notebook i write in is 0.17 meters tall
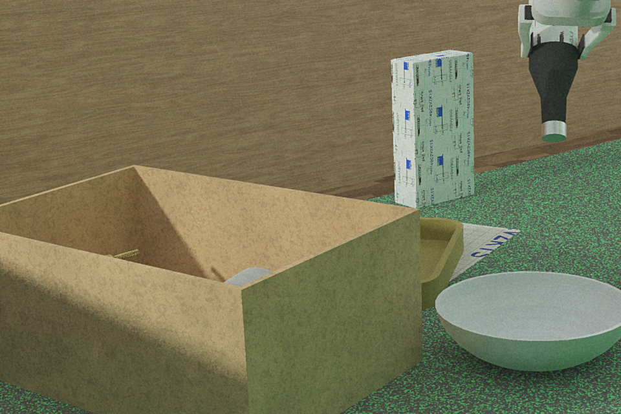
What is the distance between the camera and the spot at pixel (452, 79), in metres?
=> 1.274
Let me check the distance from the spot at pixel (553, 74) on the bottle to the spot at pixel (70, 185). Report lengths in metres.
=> 0.684
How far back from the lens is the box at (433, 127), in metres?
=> 1.272
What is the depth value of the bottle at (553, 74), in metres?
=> 1.414
